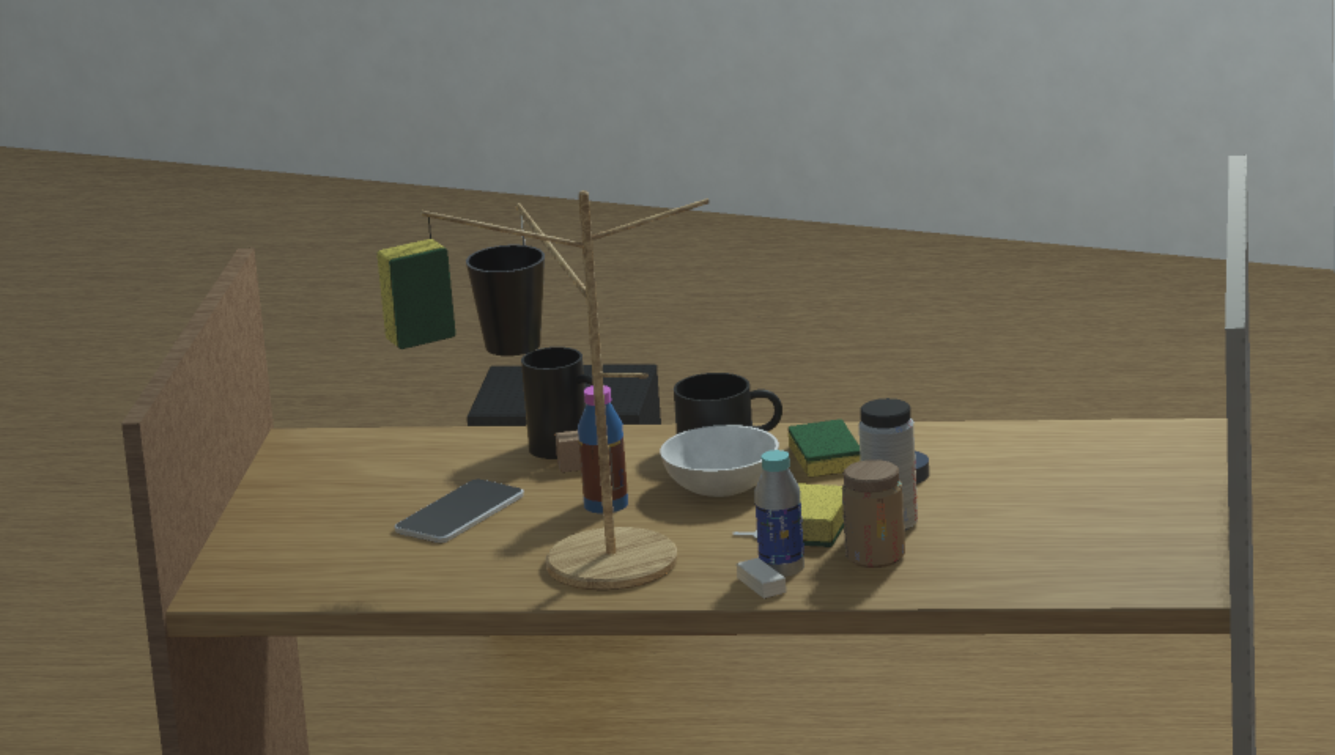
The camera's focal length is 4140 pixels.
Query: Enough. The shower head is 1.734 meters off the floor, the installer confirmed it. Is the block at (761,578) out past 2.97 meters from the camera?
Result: Yes
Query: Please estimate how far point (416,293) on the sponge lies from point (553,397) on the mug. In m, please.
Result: 0.55 meters
